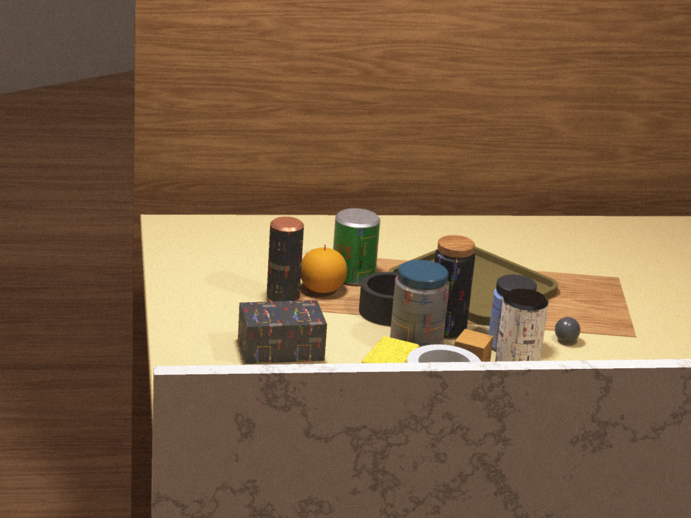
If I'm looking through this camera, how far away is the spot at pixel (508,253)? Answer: 2.57 metres
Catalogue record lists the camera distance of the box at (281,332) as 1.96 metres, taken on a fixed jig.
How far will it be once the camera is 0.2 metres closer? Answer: 1.76 metres
